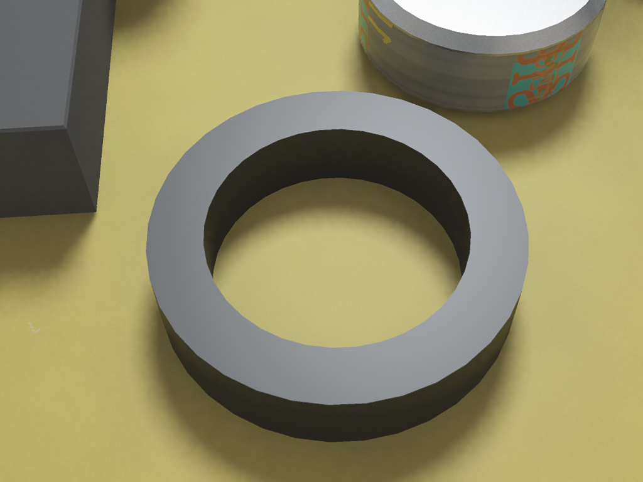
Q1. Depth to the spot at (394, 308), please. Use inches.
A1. It's 10.9 in away.

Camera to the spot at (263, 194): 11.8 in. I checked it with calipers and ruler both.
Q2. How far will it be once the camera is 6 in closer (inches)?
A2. That comes to 5.8 in.

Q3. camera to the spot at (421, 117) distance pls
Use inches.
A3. That's 11.3 in.

